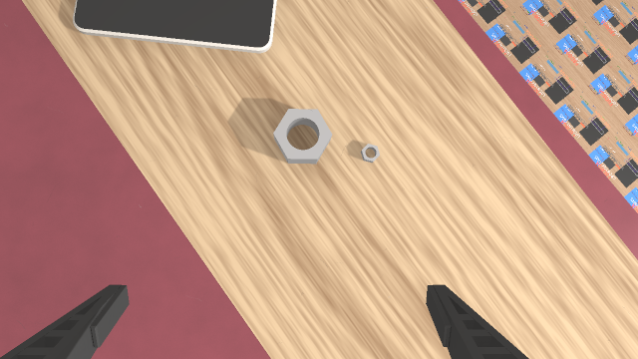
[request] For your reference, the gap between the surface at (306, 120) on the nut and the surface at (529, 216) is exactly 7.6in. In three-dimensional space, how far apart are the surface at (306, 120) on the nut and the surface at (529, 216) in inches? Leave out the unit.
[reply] 7.6
